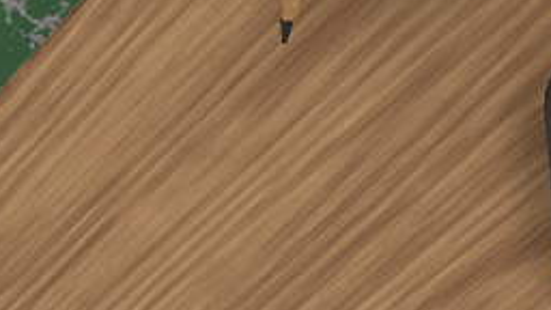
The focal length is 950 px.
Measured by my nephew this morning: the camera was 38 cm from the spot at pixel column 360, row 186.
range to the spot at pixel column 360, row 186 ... 38 cm.
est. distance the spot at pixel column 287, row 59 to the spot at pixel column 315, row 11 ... 2 cm.
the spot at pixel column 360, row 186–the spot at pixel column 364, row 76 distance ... 5 cm.
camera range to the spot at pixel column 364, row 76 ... 36 cm.
